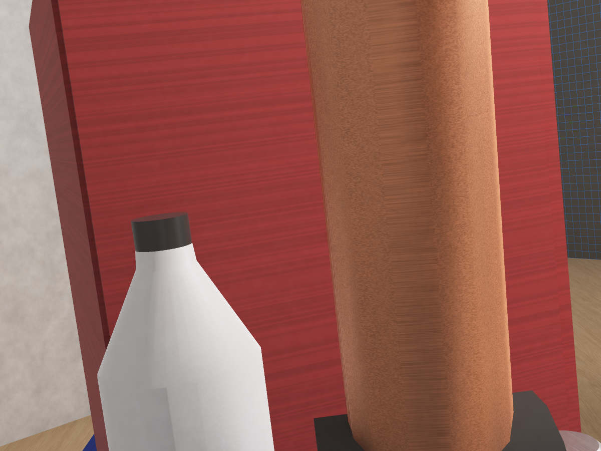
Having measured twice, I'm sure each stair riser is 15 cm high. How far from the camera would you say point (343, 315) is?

33.9 cm.

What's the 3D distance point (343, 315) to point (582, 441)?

25 cm.

